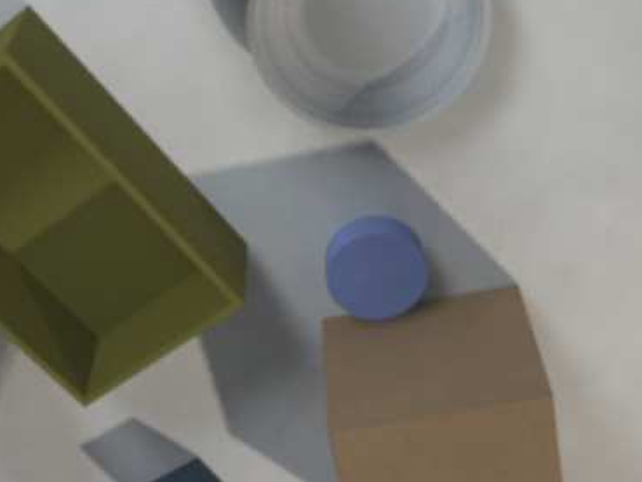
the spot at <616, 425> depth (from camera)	590mm
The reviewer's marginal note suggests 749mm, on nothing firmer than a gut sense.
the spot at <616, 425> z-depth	590mm
